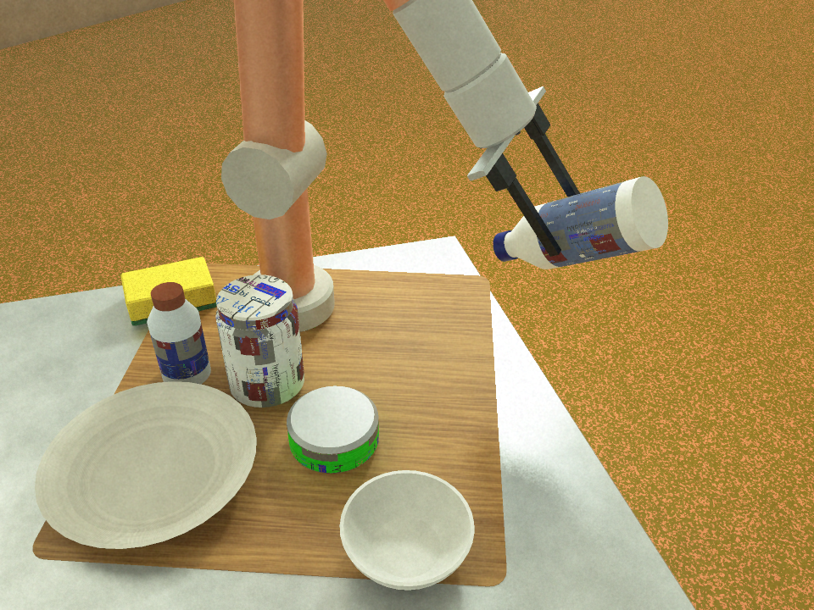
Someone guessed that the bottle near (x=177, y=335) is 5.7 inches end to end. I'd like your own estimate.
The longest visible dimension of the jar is 5.1 inches.
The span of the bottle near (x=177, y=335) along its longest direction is 4.1 inches.
